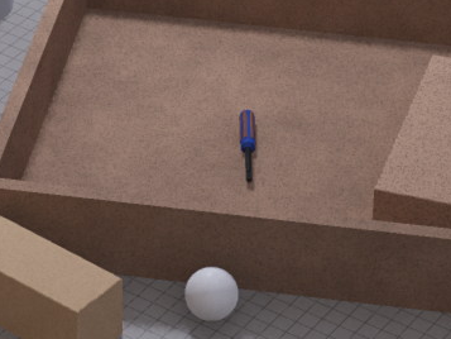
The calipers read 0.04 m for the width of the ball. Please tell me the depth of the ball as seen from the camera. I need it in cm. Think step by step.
True size ≈ 4.0 cm (as stated)
Endpoints: (186, 287), (236, 300)
Size in pixels = √((236 − 186)² + (300 − 287)²) = 52 px
Focal length ≈ 2570 px
Depth = focal length × true size ÷ size in pixels = 2570 × 4.0 ÷ 52 = 197.7 cm
